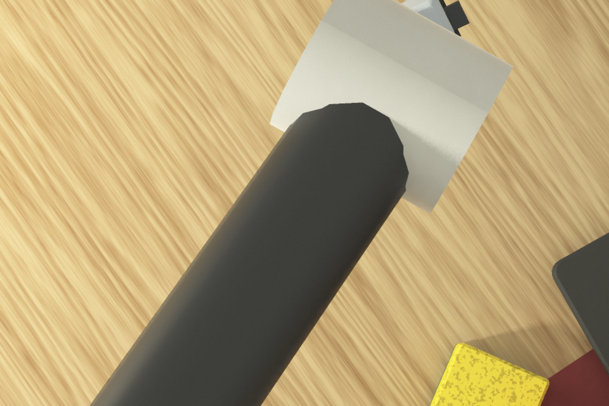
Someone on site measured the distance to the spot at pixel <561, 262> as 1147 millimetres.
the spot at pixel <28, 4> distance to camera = 1170 millimetres
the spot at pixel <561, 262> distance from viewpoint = 1147 millimetres
